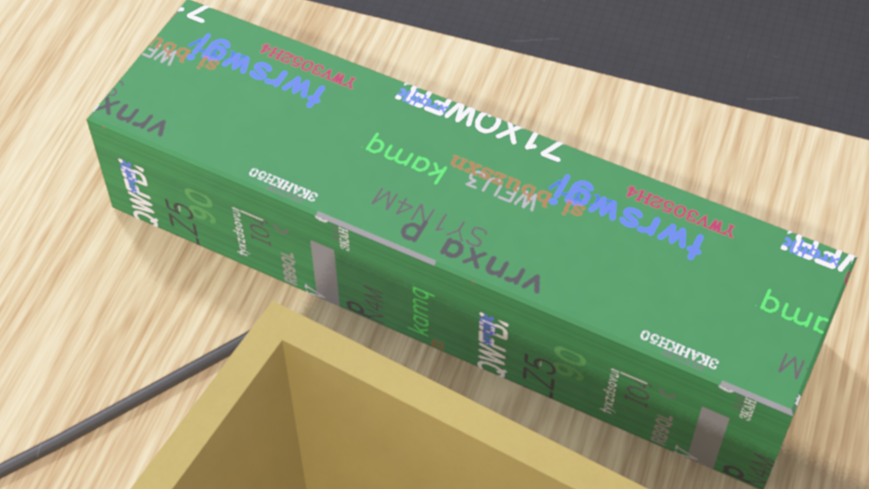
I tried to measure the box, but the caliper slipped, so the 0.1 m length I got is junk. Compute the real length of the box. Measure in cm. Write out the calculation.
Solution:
Depth ~ 34.3 cm
Edge pixels: (111, 90), (810, 374)
Size in the image = sqrt((810 - 111)**2 + (374 - 90)**2) = 754 px
Focal length ~ 1500 px
Real size = depth * size in the image / focal length = 34.3 * 754 / 1500 = 17.2 cm
